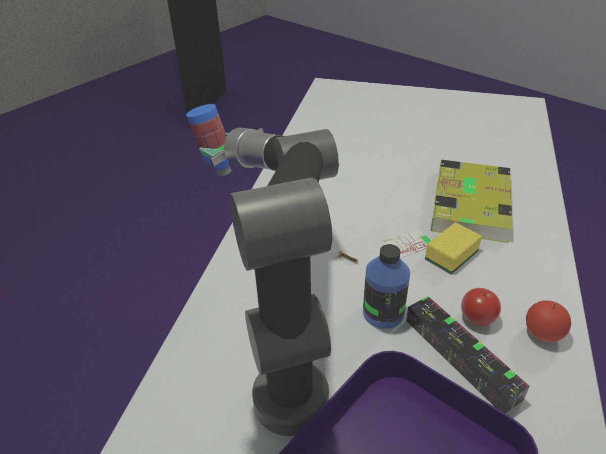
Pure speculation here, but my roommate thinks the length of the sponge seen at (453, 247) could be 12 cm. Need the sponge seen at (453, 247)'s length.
9.5 cm

